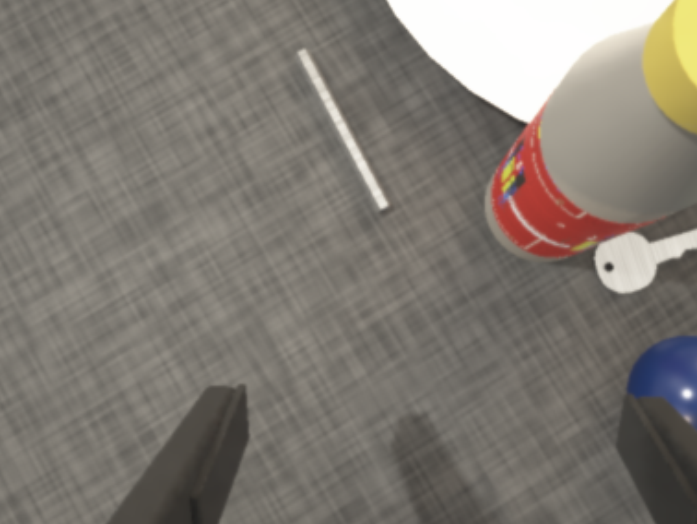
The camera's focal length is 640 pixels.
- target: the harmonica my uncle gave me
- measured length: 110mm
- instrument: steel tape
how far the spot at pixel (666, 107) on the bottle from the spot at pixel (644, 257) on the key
About 143mm.
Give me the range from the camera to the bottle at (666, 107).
About 119mm.
